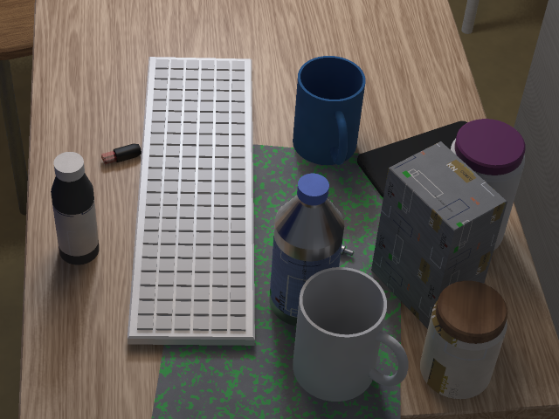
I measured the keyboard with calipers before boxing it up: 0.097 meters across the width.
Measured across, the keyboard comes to 0.097 meters.
